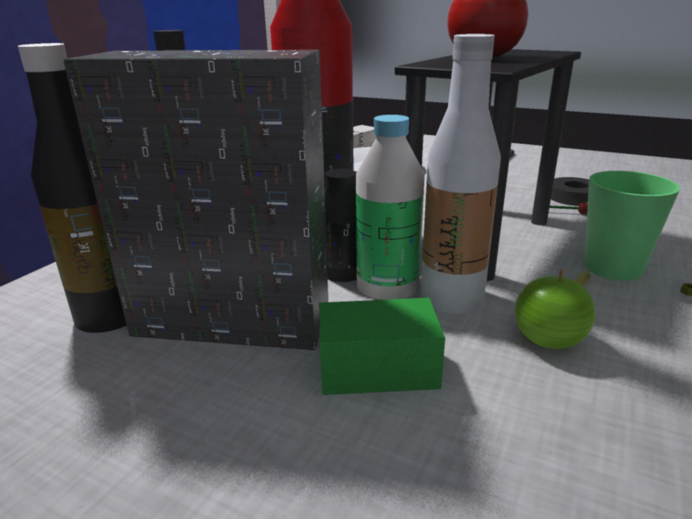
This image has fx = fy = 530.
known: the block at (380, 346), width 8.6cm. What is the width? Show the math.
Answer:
Real size ~ 8.6 cm, as given
So the width is 8.6 cm.
